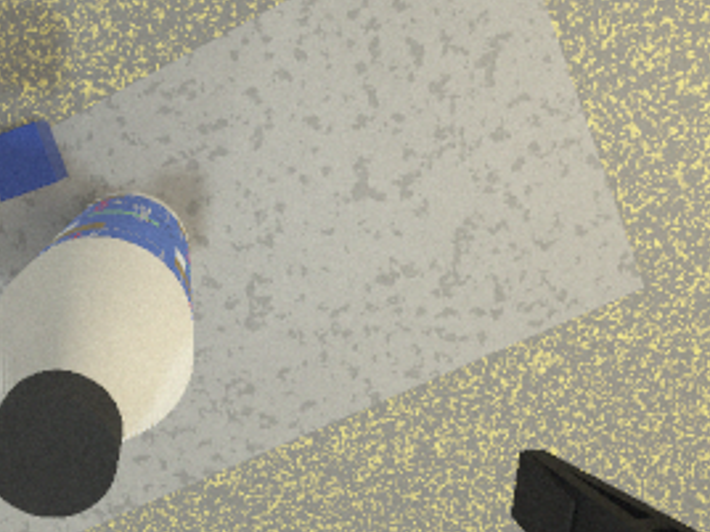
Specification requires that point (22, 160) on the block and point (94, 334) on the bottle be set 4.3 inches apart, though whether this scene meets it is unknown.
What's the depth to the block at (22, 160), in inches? 10.3 inches
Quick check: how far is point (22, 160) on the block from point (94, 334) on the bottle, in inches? 6.3 inches
